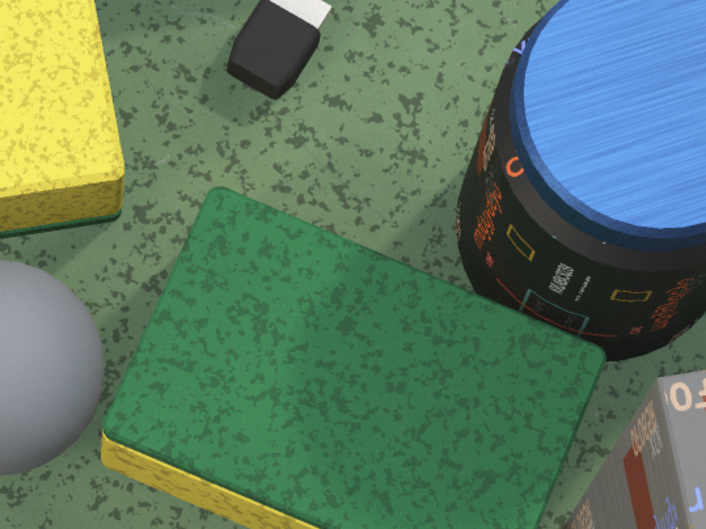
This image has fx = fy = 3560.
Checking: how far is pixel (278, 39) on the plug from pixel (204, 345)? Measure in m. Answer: 0.1 metres
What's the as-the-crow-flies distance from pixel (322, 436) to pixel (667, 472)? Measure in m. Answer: 0.145 metres
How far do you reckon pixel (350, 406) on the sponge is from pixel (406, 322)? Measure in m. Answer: 0.028 metres
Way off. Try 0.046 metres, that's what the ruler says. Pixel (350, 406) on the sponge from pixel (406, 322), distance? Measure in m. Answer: 0.046 metres
